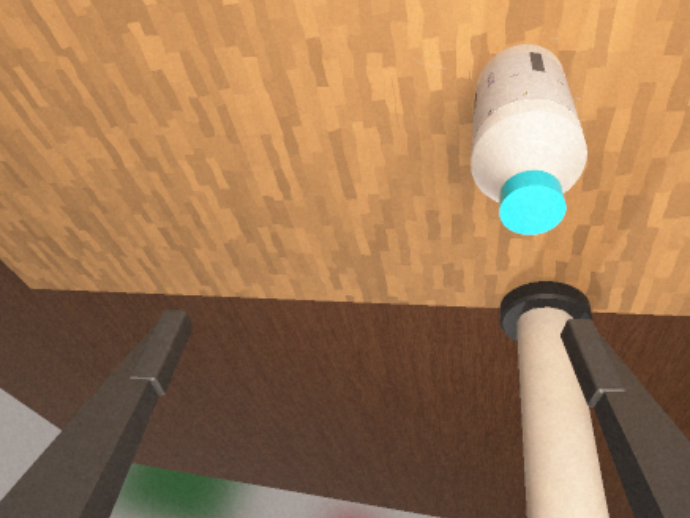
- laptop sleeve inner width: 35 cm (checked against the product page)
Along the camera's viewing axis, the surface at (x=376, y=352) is 230 cm out.
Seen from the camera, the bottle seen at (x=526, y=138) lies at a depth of 21 cm.
